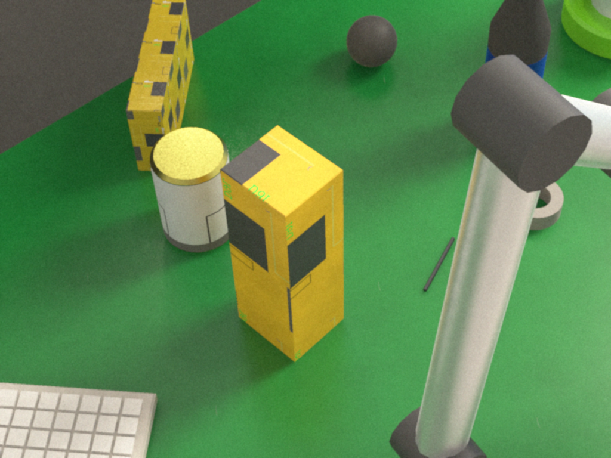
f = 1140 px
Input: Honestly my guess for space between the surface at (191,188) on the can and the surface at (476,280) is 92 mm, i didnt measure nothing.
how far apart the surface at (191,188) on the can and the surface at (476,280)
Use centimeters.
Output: About 42.5 cm
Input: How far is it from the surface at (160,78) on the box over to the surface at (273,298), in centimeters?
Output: About 29.5 cm
